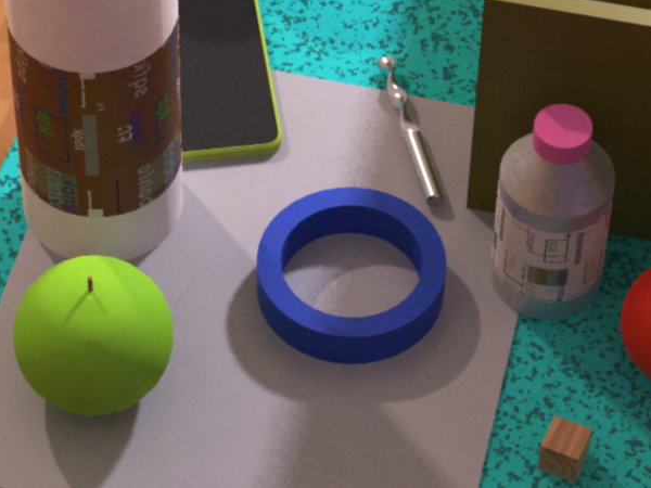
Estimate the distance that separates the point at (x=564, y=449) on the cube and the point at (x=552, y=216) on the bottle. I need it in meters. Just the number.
0.12
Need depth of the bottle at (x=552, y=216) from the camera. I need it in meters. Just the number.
1.5
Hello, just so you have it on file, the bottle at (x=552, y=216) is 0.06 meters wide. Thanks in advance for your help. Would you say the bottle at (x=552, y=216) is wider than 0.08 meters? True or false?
False.
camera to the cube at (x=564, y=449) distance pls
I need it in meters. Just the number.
1.53
